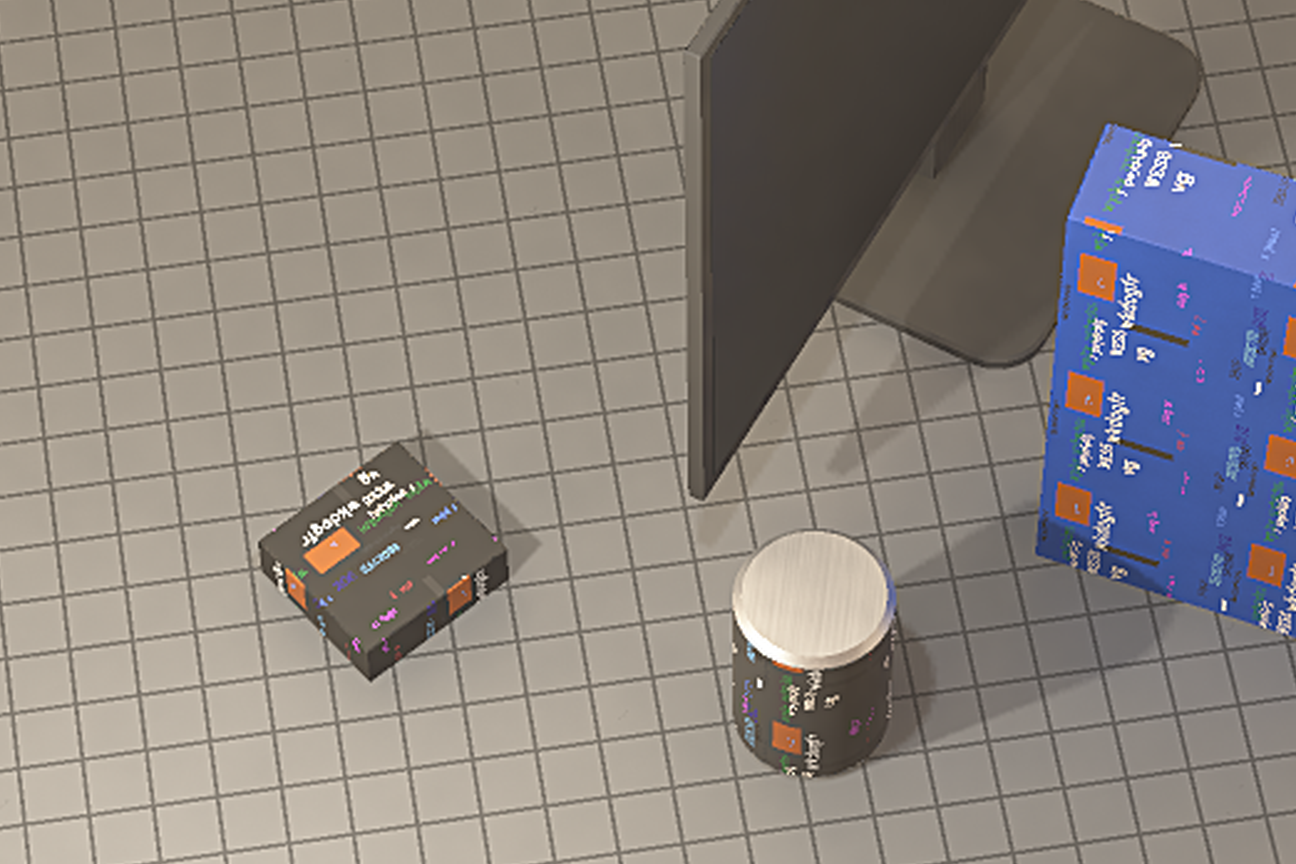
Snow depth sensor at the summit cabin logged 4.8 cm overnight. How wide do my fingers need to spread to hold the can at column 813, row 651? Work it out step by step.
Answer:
Distance ≈ 242.5 cm
Edges: (733, 652), (892, 652)
Span in the image = 892 − 733 = 159 px
Focal length ≈ 5370 px
True span = distance × span in the image ÷ focal length = 242.5 × 159 ÷ 5370 = 7.2 cm
